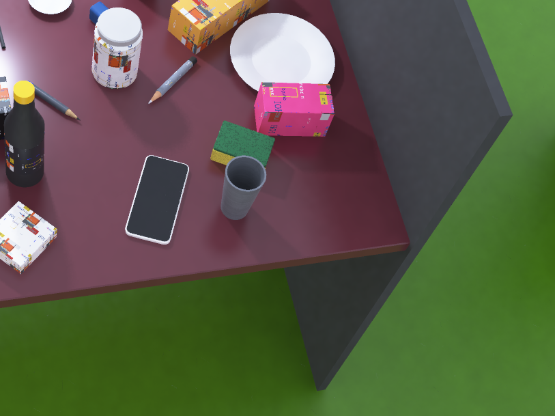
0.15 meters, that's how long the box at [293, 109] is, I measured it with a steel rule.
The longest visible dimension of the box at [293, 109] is 0.15 meters.
